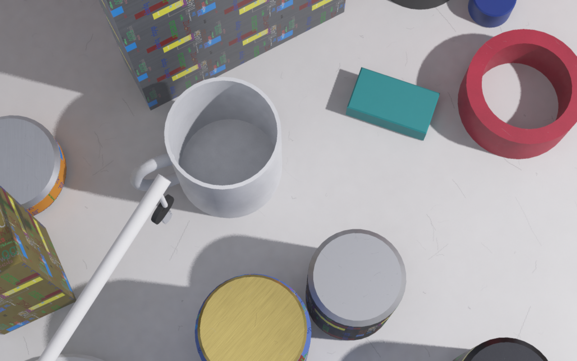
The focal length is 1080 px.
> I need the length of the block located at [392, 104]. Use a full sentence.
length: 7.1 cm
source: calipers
The true length of the block located at [392, 104], not its pixel size, is 7.1 cm.
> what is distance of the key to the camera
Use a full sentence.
Relative to the camera, the key sits at a depth of 69.9 cm.
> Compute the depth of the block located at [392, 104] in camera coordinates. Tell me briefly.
The depth at the block located at [392, 104] is 92.8 cm.
